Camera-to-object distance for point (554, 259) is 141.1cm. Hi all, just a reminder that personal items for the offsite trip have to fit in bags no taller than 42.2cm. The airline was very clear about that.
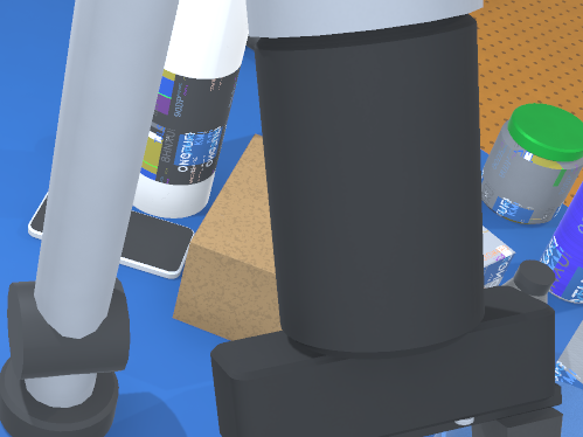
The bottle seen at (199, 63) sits 123.2cm from the camera.
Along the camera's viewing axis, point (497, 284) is 114.3cm out.
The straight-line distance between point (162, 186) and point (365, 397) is 100.2cm.
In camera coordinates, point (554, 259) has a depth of 141.1cm.
